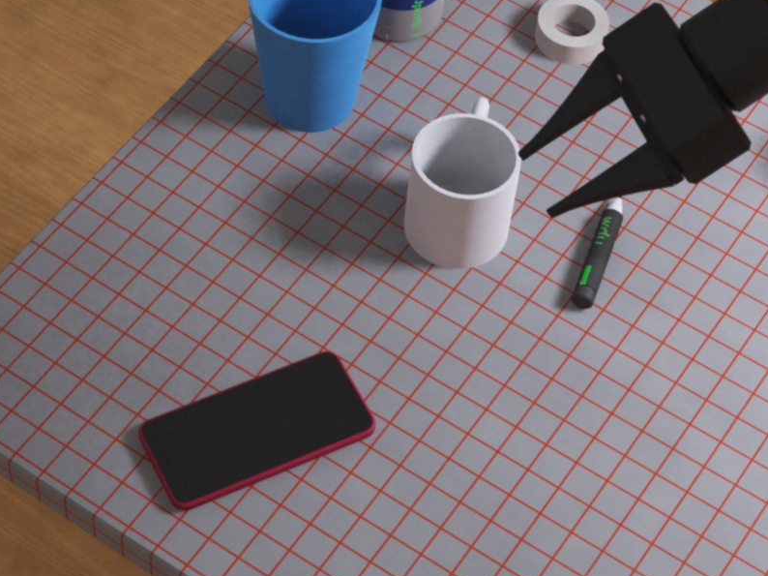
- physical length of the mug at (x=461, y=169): 11 cm.
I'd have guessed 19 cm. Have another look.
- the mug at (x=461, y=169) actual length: 11 cm.
